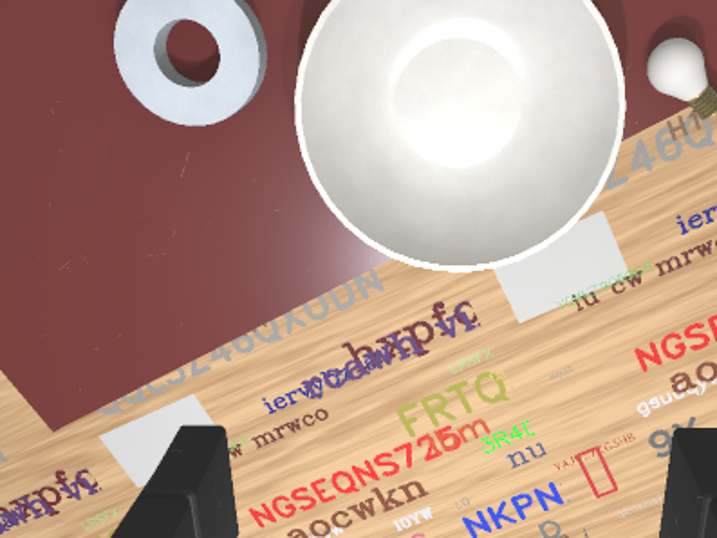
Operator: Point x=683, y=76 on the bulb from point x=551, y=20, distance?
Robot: About 69 millimetres.
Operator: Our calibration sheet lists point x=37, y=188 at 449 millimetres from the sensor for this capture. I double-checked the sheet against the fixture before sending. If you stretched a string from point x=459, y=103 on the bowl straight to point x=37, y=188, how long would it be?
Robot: About 233 millimetres.
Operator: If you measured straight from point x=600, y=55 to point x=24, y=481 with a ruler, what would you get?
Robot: About 430 millimetres.
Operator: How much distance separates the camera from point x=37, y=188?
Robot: 449 millimetres.
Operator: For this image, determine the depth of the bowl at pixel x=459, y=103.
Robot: About 406 millimetres.
